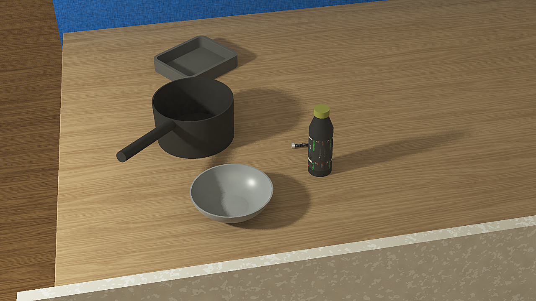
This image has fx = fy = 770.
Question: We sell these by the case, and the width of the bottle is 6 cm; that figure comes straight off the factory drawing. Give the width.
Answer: 6 cm.

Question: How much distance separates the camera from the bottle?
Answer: 193 cm.

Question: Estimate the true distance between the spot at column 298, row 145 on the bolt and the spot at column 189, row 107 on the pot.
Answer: 35 cm.

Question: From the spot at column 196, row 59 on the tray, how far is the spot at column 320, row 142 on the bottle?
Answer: 71 cm.

